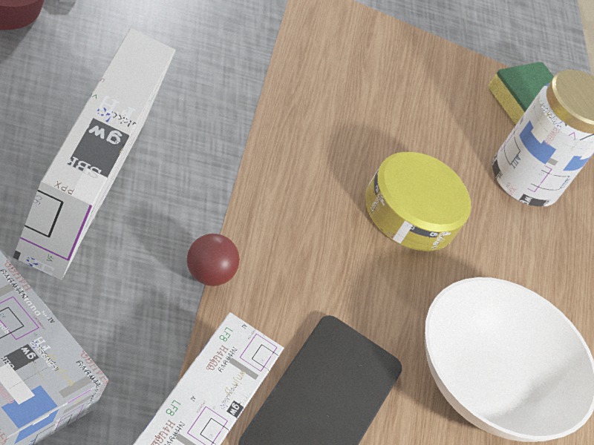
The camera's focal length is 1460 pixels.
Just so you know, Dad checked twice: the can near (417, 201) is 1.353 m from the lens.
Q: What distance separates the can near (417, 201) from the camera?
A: Depth: 1.353 m.
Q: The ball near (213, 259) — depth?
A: It's 1.219 m away.
